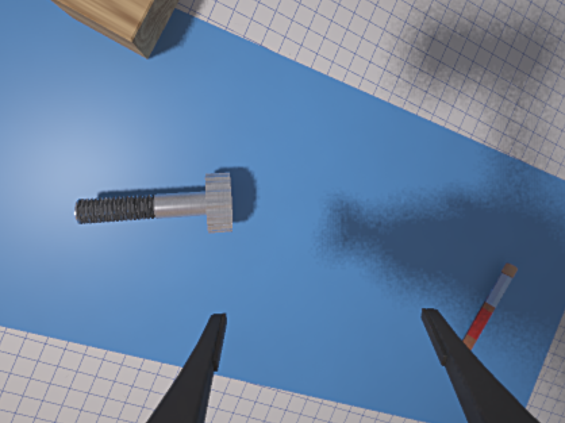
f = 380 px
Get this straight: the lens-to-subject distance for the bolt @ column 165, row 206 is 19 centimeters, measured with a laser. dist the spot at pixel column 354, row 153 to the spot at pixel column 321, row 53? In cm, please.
6.2
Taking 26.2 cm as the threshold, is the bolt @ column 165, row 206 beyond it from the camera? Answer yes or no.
no
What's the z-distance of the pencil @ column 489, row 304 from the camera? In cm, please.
25.5
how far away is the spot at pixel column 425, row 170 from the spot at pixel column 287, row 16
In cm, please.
12.5
